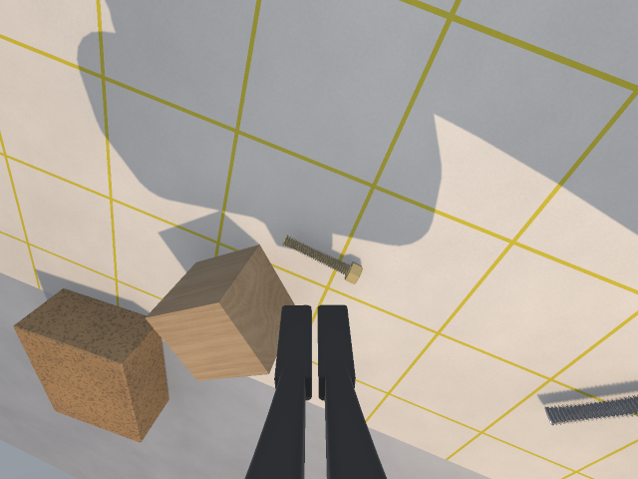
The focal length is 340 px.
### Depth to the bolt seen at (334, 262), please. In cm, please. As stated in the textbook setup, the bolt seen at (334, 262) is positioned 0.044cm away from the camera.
That 0.044cm doesn't fit this picture. I'd estimate 13.7cm.

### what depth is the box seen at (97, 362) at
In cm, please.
17.3cm

